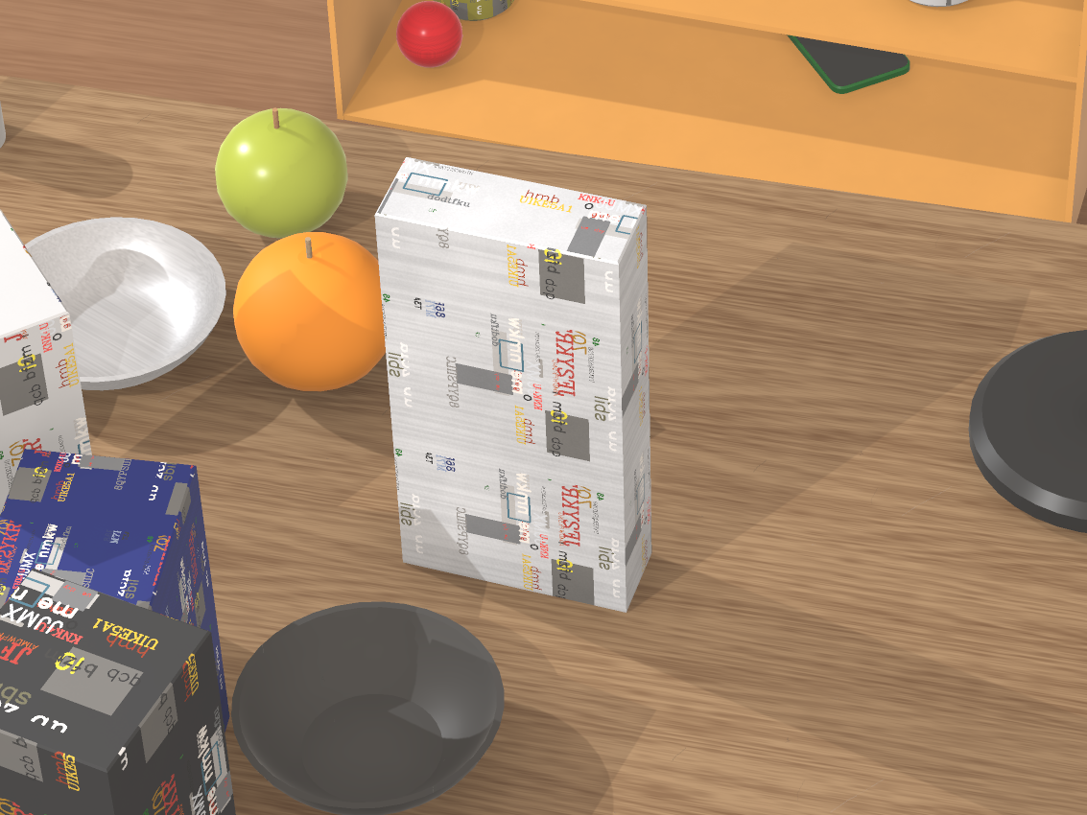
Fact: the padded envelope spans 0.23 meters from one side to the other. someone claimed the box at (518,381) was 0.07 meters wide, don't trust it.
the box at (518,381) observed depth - 1.51 meters
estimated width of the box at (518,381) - 0.1 meters
